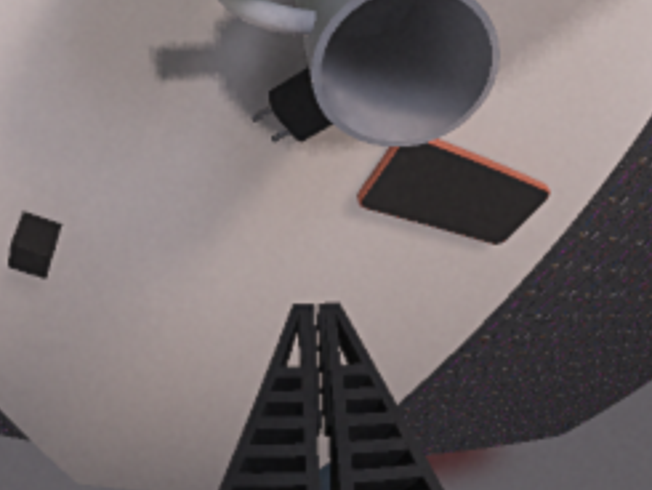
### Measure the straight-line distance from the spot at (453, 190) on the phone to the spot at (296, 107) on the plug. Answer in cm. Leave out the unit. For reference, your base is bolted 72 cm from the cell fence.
14.4

